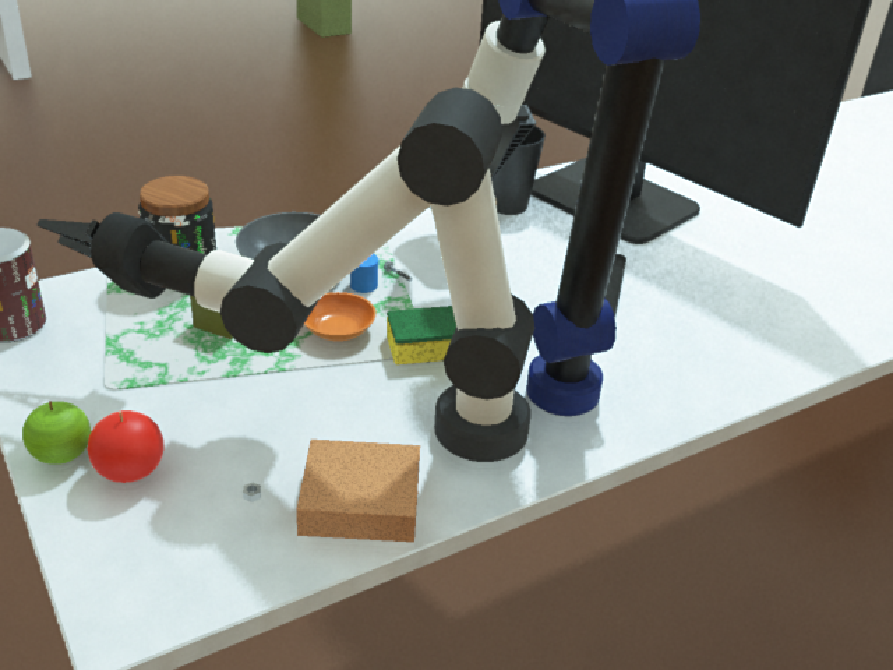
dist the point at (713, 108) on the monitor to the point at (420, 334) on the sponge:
0.513m
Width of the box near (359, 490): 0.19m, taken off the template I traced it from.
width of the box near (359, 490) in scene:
0.19m
